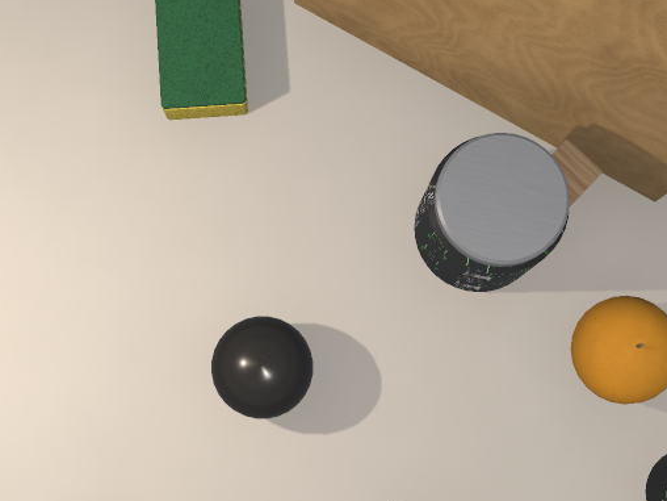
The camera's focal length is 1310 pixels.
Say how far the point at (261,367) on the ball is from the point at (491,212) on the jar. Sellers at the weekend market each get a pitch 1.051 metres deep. Looks like 0.174 metres.
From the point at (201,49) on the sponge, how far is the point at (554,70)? My estimate is 0.245 metres.
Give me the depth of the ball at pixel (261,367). Maybe 0.825 metres.
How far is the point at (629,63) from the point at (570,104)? The distance is about 0.11 metres.
